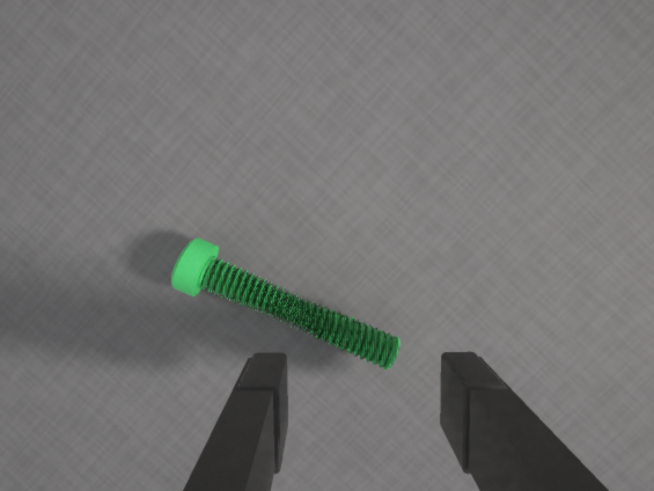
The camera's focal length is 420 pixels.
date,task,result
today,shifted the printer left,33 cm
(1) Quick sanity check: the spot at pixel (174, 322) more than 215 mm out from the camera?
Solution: no
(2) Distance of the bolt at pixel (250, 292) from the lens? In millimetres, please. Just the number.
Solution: 135
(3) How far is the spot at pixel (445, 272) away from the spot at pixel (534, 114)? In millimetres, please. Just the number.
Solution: 61
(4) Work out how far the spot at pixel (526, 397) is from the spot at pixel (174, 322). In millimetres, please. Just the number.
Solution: 130
